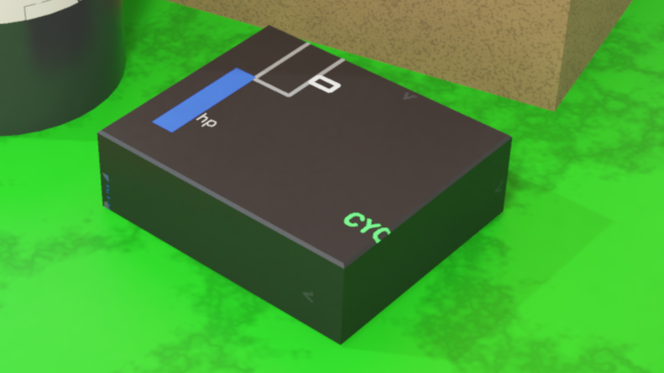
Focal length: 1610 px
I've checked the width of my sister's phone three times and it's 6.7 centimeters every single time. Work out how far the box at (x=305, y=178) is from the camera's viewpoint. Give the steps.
Real span ≈ 9.2 cm
Edge pixels: (166, 88), (449, 254)
Span in pixels = √((449 - 166)² + (254 - 88)²) = 328 px
Distance from the camera = focal length · real span / span in pixels = 1610 · 9.2 / 328 = 45.2 cm
